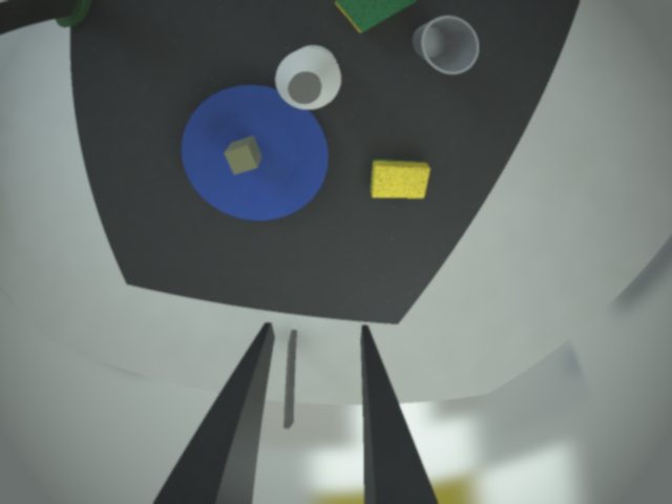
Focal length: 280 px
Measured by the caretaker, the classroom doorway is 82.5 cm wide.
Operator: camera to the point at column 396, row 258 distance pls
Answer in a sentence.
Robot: Seen from the camera, the point at column 396, row 258 lies at a depth of 63.6 cm.
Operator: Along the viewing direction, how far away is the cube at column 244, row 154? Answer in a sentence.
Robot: The cube at column 244, row 154 sits 39.5 cm from the camera.
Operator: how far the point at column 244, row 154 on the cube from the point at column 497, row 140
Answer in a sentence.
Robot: A straight line from the point at column 244, row 154 on the cube to the point at column 497, row 140 would be 44.6 cm long.
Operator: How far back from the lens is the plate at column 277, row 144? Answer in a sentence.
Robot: Relative to the camera, the plate at column 277, row 144 sits at a depth of 42.9 cm.
